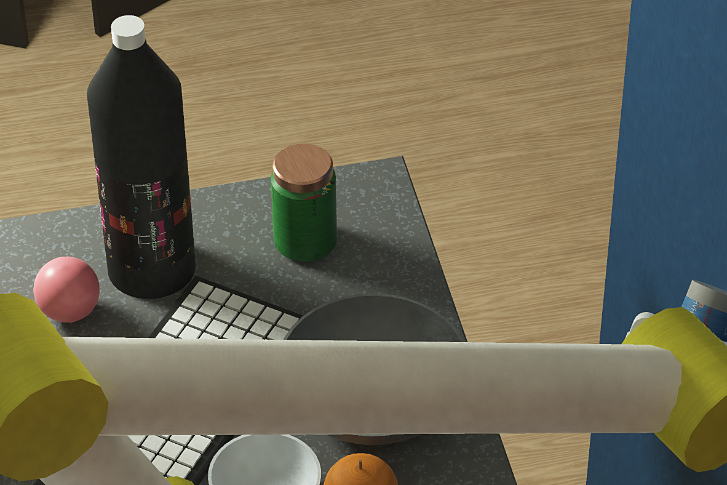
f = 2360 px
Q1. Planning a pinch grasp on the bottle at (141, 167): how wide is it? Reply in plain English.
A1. Probably around 0.09 m.

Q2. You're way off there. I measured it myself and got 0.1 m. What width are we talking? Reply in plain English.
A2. The stated value is 0.1 m.

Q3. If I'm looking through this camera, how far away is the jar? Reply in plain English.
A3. Depth: 2.63 m.

